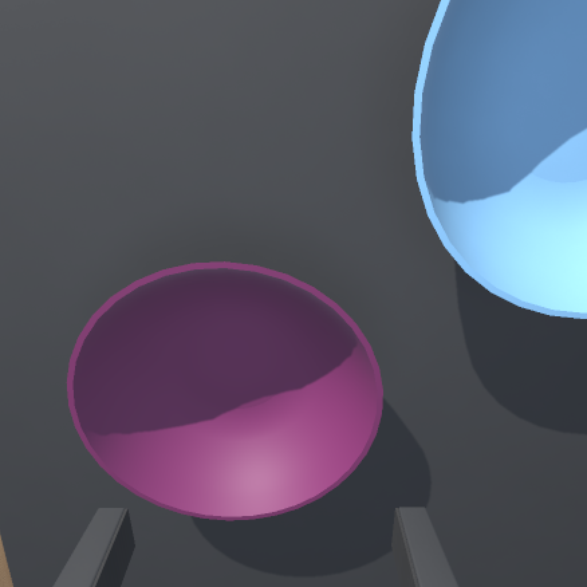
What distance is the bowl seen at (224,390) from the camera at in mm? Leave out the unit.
279
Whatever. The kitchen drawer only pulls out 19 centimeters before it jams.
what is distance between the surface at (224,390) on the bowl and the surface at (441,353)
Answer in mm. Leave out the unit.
135
